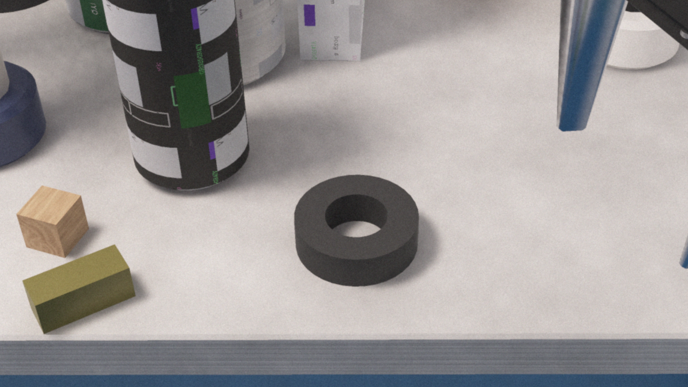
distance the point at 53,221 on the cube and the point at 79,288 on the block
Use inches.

about 1.9 inches

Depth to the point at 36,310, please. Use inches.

about 19.3 inches

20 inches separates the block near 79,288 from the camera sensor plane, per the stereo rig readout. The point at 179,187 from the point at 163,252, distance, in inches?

about 1.7 inches

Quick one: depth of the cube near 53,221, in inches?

about 21.2 inches

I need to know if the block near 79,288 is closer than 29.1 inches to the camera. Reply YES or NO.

YES

